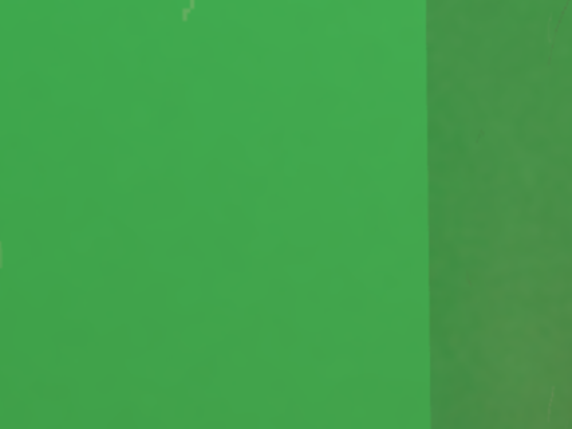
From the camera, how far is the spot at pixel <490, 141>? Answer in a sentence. Measured from the camera, the spot at pixel <490, 141> is 31.9 centimetres away.
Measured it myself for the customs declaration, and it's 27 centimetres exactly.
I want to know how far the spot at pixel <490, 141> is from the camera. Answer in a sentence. The depth of the spot at pixel <490, 141> is 27 centimetres.
